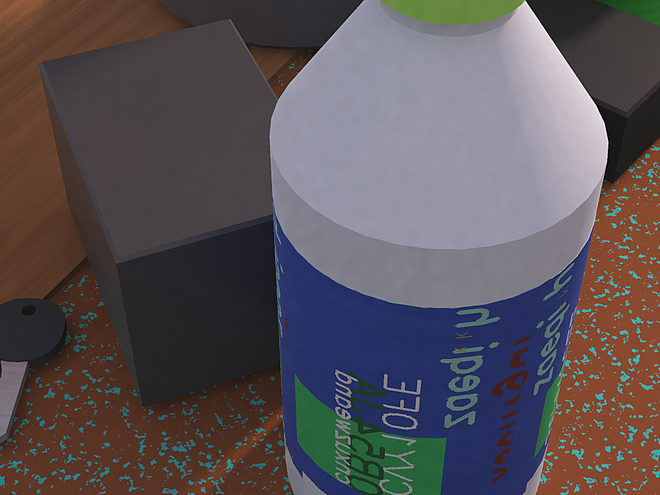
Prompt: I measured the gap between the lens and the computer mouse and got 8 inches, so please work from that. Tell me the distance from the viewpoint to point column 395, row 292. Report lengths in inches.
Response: 9.2 inches

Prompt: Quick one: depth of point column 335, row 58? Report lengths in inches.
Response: 9.1 inches

